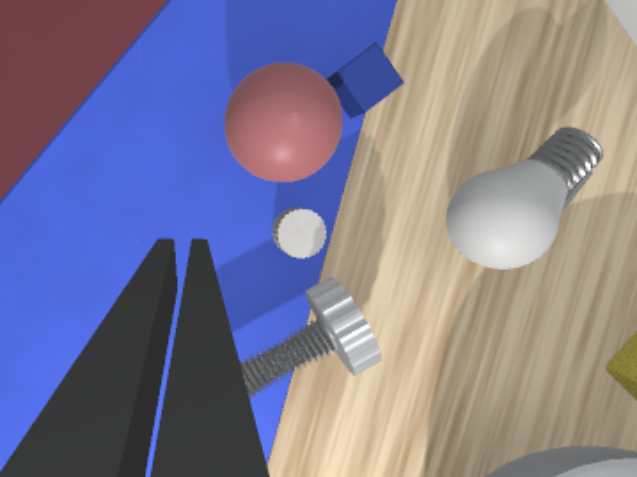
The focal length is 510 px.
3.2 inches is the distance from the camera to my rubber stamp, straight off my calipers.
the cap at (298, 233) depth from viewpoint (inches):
10.5
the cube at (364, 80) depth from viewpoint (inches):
10.2
